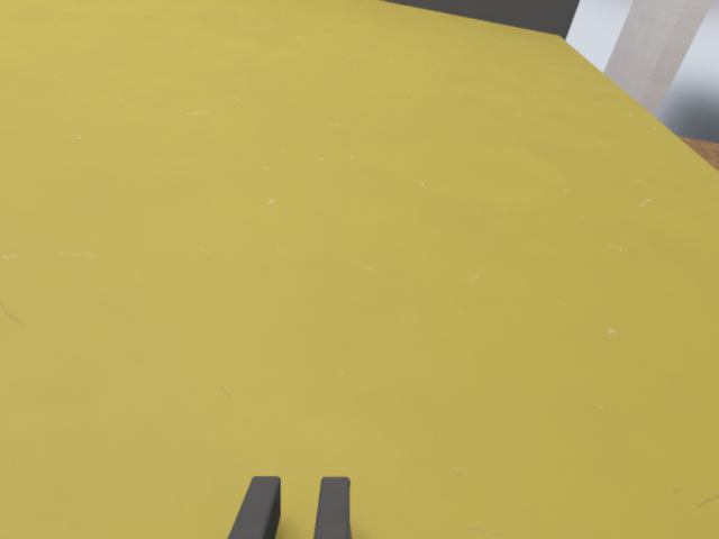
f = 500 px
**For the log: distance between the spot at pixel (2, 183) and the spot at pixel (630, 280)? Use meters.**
0.26 meters

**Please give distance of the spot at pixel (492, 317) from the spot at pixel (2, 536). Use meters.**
0.14 meters

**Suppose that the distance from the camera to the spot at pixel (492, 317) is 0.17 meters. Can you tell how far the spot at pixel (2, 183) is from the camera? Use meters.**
0.19 meters

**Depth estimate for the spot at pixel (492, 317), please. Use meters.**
0.17 meters

